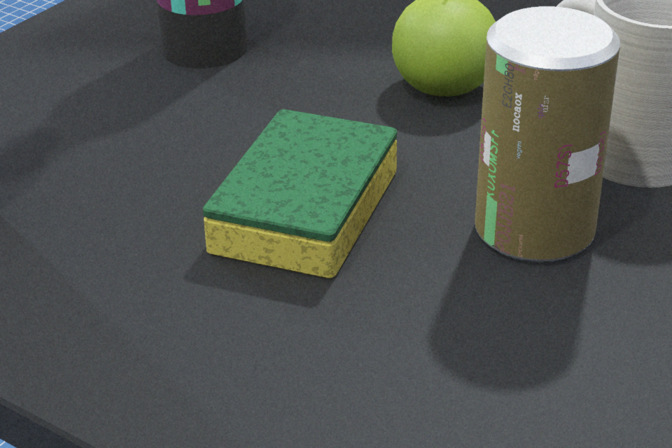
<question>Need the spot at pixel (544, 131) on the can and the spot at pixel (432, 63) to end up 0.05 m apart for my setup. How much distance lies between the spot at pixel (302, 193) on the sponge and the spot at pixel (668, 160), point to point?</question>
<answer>Roughly 0.216 m.</answer>
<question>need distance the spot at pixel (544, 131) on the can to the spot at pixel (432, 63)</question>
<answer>Roughly 0.178 m.</answer>
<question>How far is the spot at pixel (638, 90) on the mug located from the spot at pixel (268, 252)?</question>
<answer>Roughly 0.226 m.</answer>
